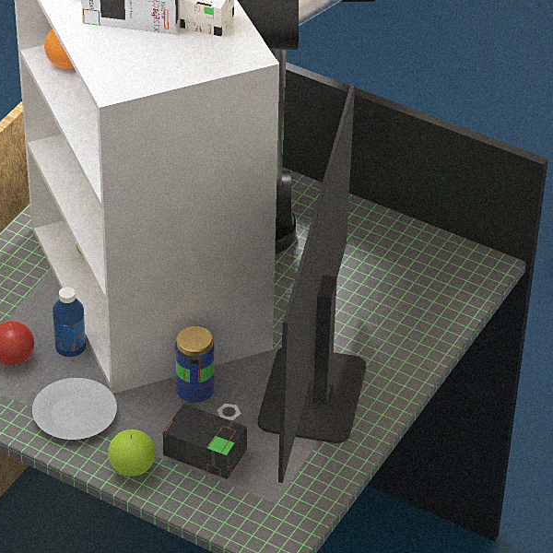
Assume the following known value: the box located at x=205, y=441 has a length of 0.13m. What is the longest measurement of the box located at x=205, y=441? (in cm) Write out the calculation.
Real span ≈ 13.0 cm (given)
So the length is 13.0 cm.
